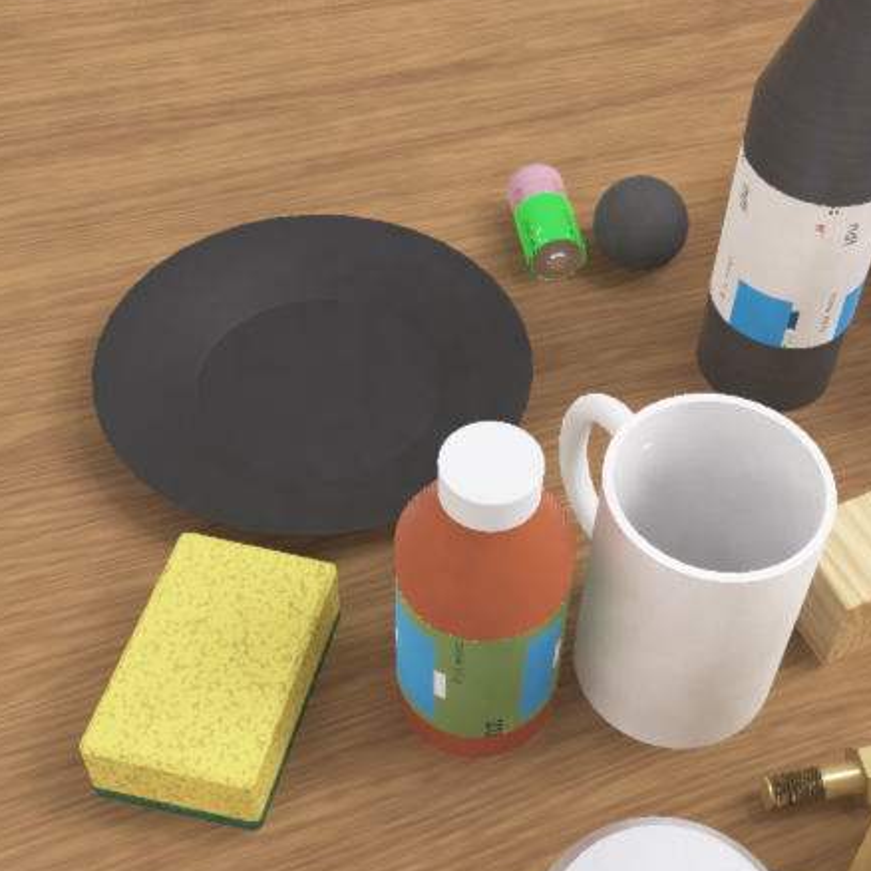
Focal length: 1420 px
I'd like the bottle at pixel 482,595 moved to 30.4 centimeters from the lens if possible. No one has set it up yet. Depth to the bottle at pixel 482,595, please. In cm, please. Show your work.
Actual span ≈ 5.2 cm
Edges: (396, 589), (569, 589)
Span in pixels = 569 - 396 = 173 px
Distance from the camera = focal length · actual span / span in pixels = 1420 · 5.2 / 173 = 42.7 cm
